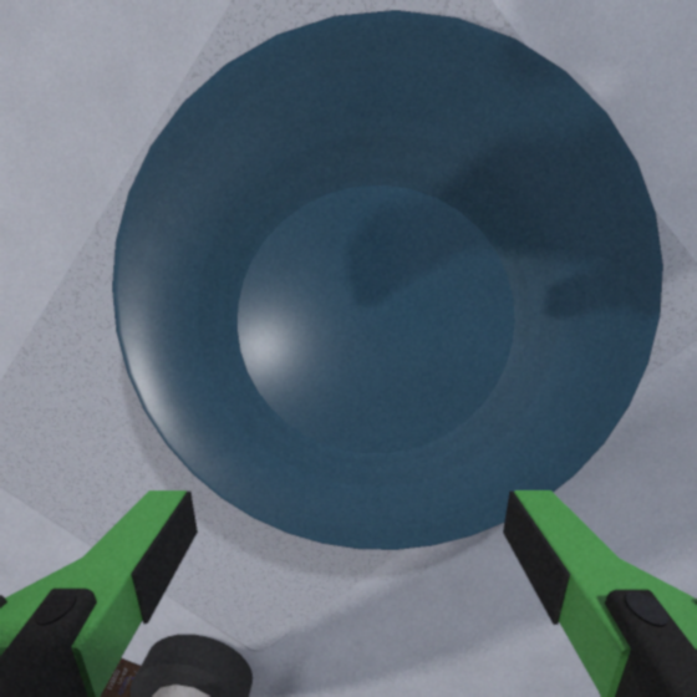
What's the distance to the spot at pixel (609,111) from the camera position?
Approx. 138 mm.
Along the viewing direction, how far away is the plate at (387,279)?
Approx. 158 mm.
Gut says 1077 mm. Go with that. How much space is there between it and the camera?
Approx. 158 mm.
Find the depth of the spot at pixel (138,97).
Approx. 147 mm.
